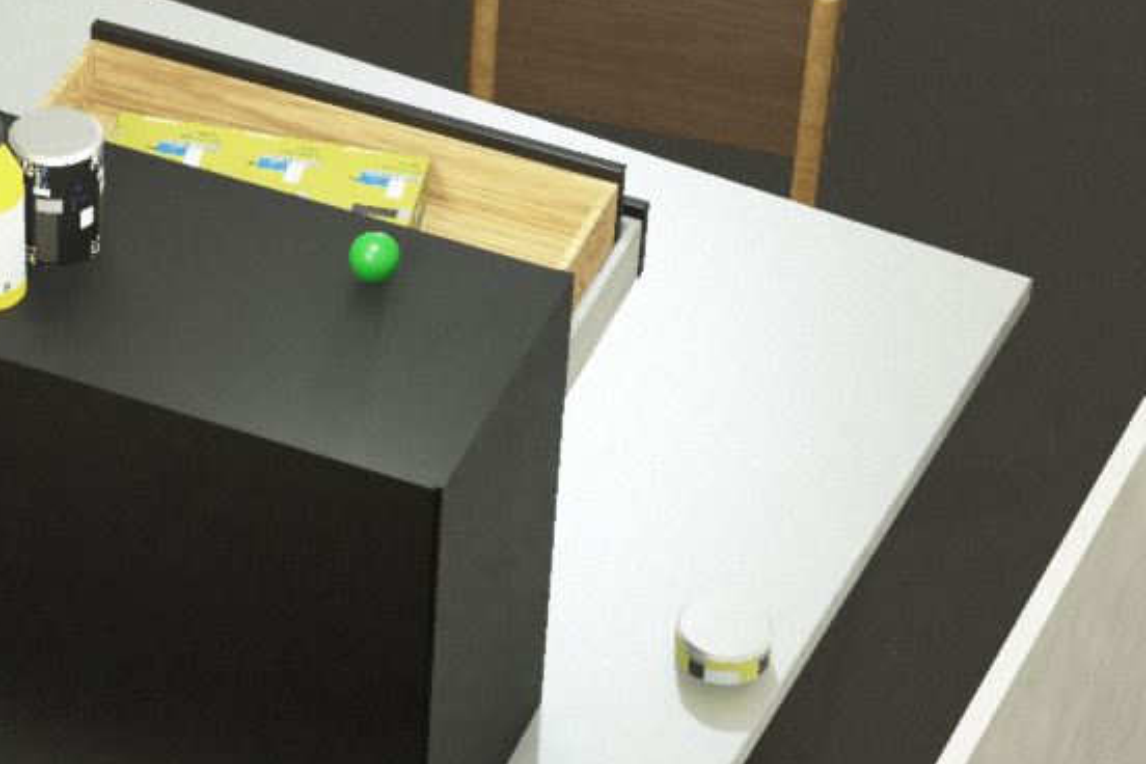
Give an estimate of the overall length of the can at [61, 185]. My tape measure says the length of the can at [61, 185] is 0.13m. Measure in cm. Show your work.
Real size ≈ 13.0 cm (your figure)
Answer: 13.0 cm
